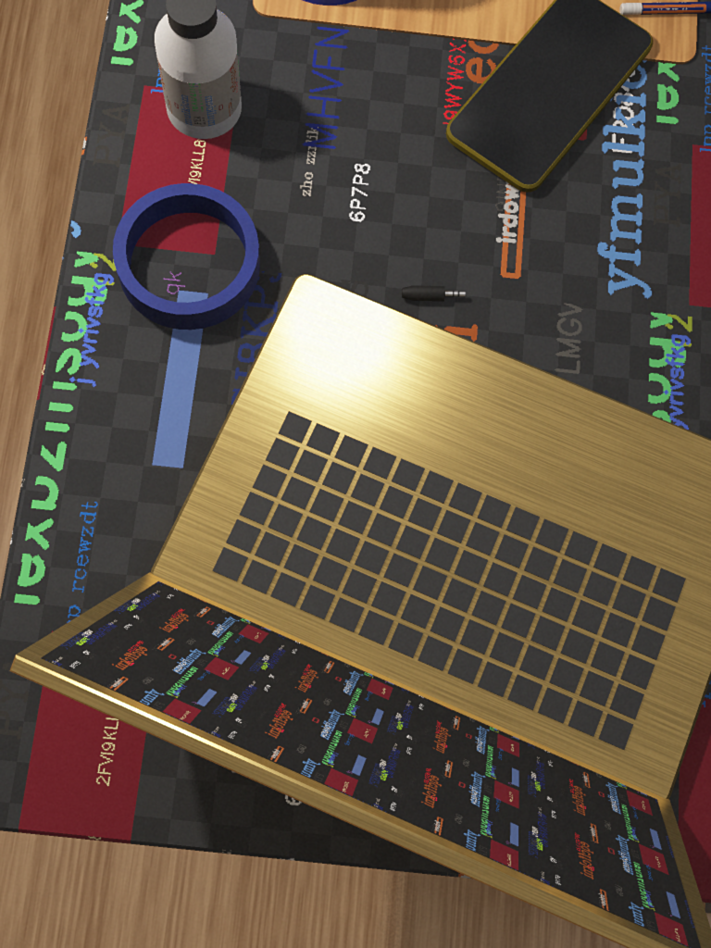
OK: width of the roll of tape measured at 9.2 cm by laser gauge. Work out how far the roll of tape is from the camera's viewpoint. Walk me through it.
Actual size ~ 9.2 cm (from the question)
Endpoints: (113, 256), (258, 256)
Size in pixels = 258 - 113 = 145 px
Focal length ~ 1270 px
Depth = focal length * actual size / size in pixels = 1270 * 9.2 / 145 = 80.6 cm
